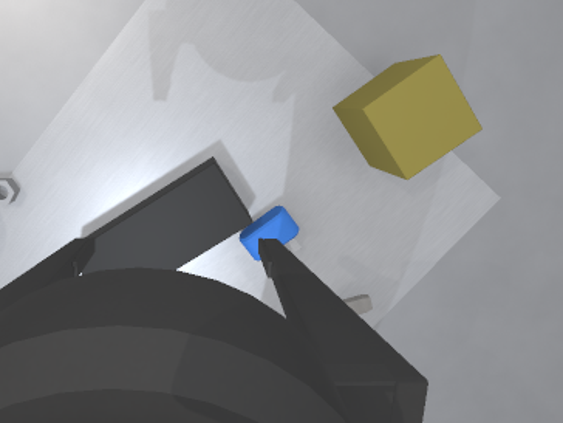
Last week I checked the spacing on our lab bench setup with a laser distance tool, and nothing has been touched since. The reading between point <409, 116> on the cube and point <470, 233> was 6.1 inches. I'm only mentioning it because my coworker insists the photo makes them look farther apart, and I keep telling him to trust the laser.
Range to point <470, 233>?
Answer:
14.5 inches from the camera.
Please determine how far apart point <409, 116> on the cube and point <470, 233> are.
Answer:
I get 6.1 inches.
